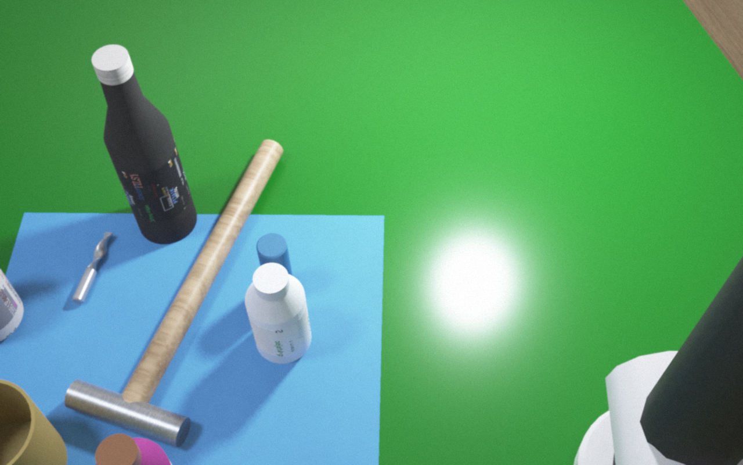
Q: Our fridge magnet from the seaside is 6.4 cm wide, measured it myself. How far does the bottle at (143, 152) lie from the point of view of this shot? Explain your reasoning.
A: Actual size ≈ 5.8 cm
Edge pixels: (110, 156), (171, 131)
Apparent size = √((171 − 110)² + (156 − 131)²) = 66 px
Focal length ≈ 900 px
Distance from the camera = focal length × actual size / apparent size = 900 × 5.8 / 66 = 79.1 cm
